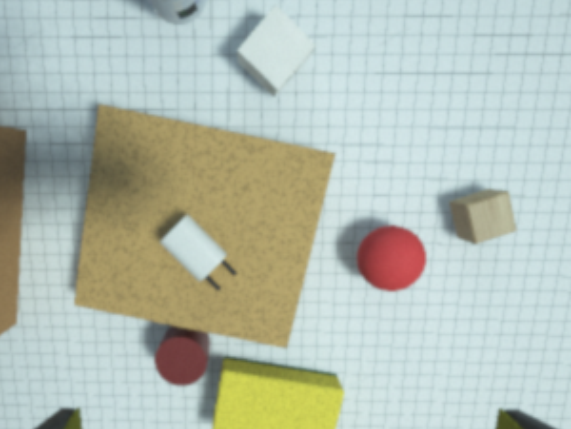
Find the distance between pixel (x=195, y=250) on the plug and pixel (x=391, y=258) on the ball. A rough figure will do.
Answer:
16 cm.
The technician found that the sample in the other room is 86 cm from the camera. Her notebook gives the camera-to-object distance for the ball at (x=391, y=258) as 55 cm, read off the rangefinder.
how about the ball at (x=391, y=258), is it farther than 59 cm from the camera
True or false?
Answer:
False.
